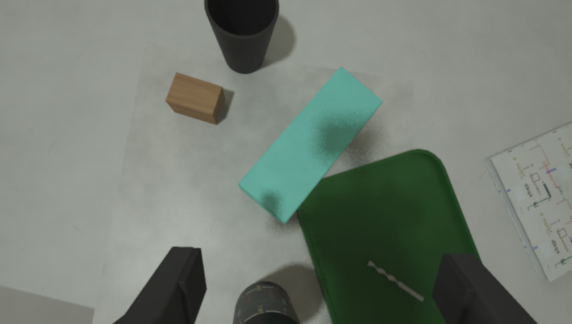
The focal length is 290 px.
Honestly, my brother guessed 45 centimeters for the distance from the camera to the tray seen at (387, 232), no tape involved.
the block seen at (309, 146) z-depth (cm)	25
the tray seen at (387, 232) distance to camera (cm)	32.7
